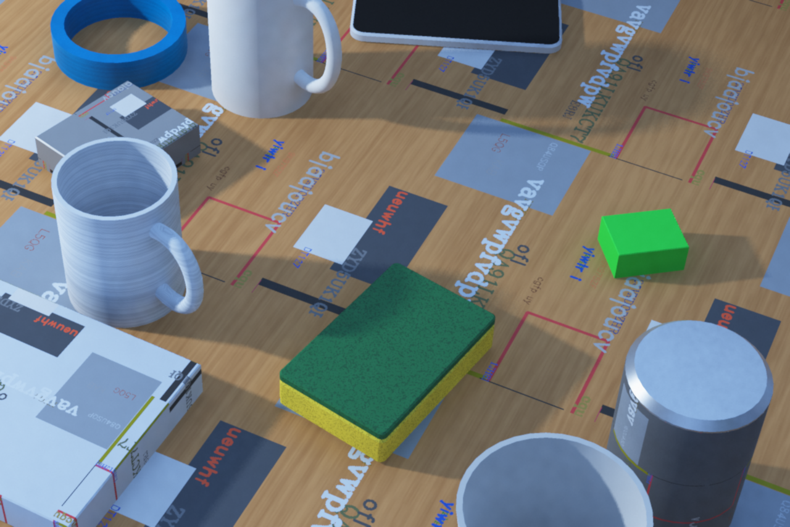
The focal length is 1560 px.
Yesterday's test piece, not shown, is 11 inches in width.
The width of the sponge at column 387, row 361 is 3.1 inches.
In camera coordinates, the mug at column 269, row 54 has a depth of 40.8 inches.
